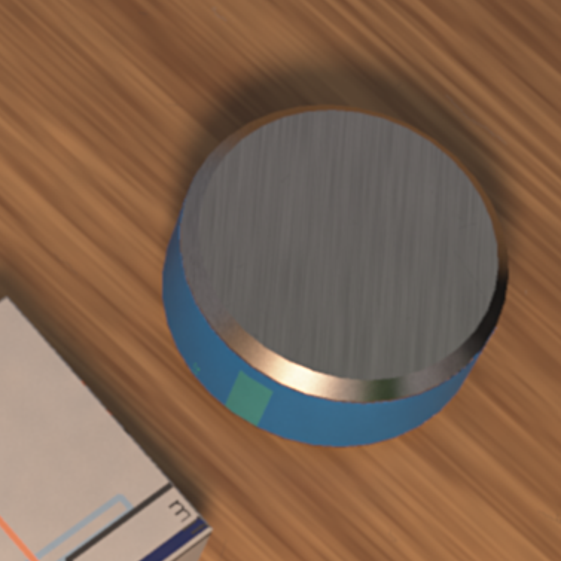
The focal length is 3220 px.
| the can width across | 0.08 metres |
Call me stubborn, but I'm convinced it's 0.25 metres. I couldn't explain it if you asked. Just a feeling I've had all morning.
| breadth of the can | 0.08 metres |
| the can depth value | 0.8 metres |
